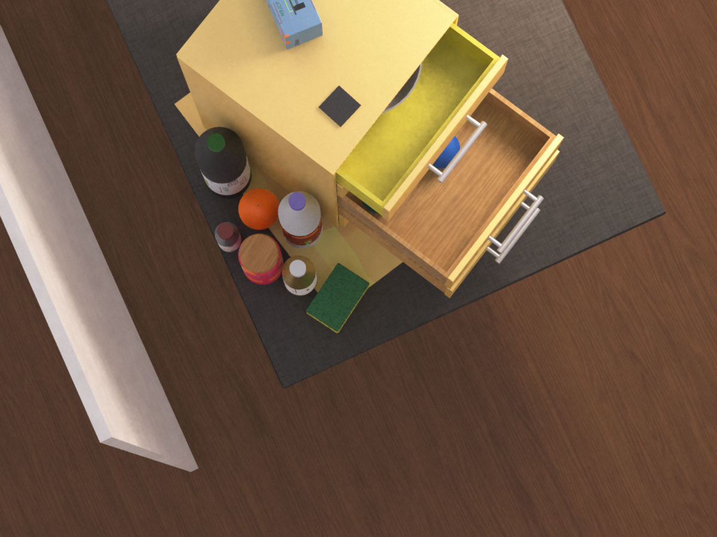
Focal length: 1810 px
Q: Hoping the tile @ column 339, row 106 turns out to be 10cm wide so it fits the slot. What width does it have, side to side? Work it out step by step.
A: Depth ~ 292.7 cm
Edge pixels: (328, 96), (350, 116)
Size in the image = sqrt((350 - 328)**2 + (116 - 96)**2) = 30 px
Physical size = depth * size in the image / focal length = 292.7 * 30 / 1810 = 4.9 cm
